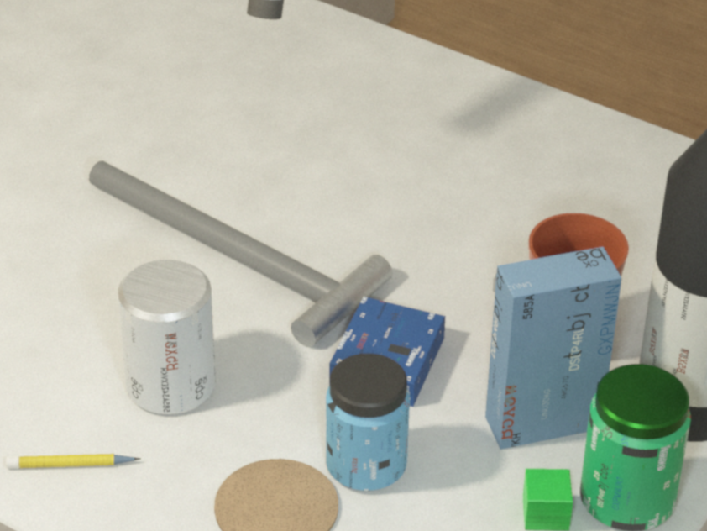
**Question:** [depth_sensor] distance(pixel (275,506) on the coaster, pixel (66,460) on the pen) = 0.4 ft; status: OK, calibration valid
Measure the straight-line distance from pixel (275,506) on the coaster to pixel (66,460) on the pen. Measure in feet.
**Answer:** 0.4

